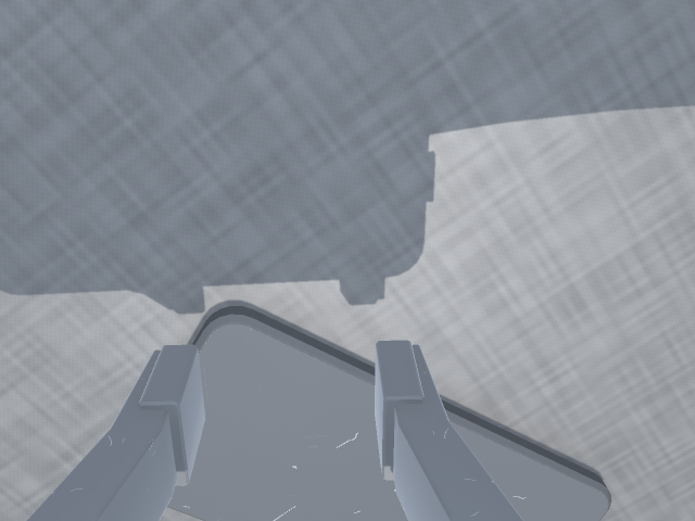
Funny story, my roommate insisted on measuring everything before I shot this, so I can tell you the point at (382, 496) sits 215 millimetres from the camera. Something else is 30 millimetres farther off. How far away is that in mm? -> 245 millimetres.
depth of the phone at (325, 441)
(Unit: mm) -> 204 millimetres.
